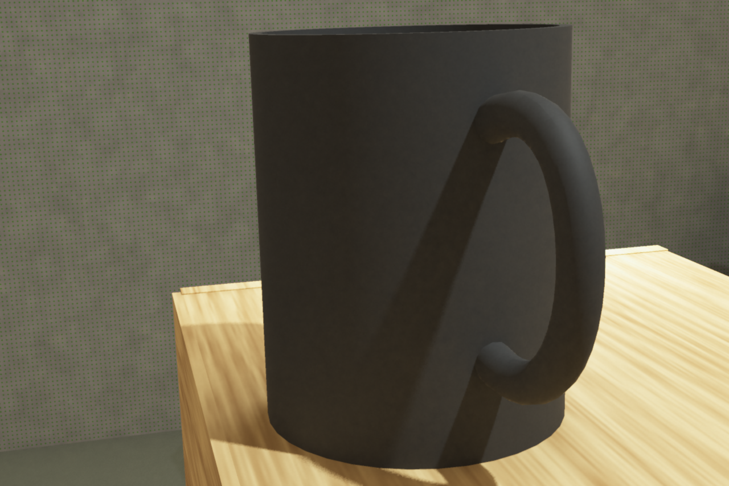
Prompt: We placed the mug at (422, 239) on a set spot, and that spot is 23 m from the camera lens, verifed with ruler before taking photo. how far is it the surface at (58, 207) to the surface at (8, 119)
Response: Approximately 25.2 centimetres.

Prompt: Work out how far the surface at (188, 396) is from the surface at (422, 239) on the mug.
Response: Approximately 14.6 centimetres.

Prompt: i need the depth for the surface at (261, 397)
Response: Approximately 28.8 centimetres.

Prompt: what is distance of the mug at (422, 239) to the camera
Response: 23 m can't be right. It looks like about 22.8 centimetres.

